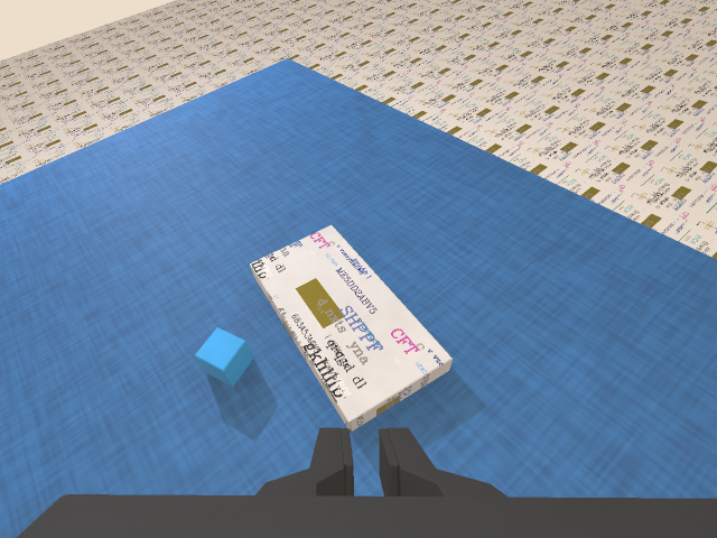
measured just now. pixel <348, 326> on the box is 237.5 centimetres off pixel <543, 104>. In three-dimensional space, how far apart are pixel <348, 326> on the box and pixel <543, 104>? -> 237.5 centimetres
